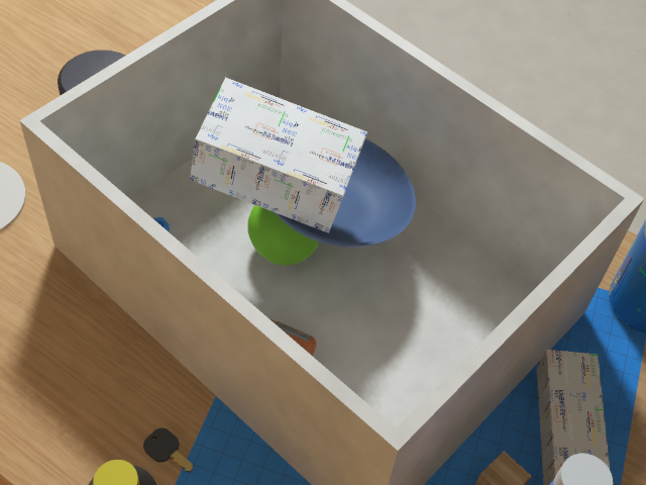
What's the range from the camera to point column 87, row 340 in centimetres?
85.7
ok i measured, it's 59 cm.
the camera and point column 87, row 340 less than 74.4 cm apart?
Yes
